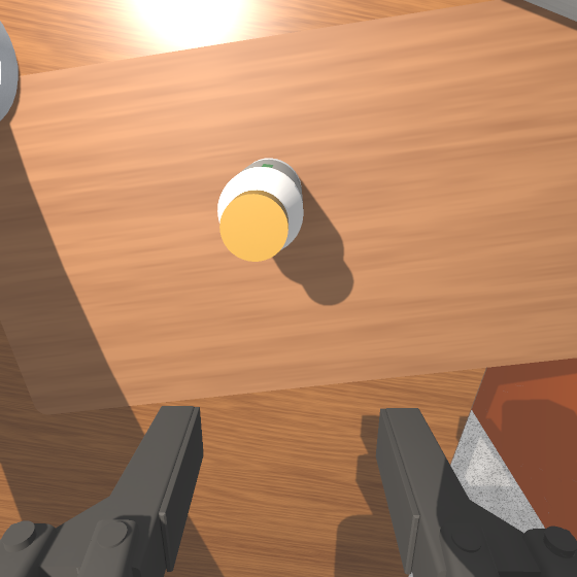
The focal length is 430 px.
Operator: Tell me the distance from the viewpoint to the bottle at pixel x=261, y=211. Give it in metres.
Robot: 0.187 m
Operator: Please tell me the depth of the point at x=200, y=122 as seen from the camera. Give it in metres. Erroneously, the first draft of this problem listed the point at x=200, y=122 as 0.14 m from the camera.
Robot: 0.288 m
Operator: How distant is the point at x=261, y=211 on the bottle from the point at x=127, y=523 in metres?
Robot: 0.137 m
